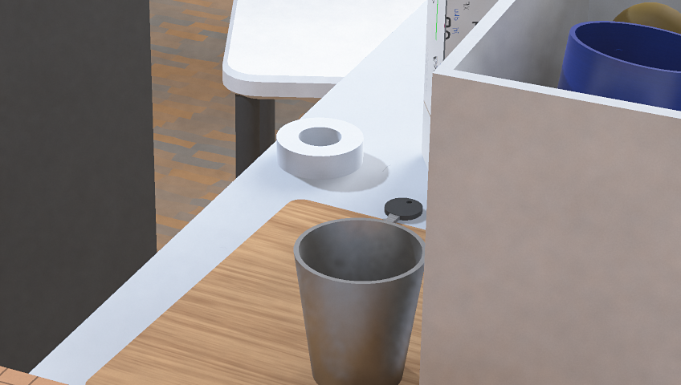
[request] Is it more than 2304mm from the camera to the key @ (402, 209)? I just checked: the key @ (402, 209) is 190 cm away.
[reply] No
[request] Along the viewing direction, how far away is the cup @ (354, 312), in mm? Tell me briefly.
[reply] 1571mm from the camera.
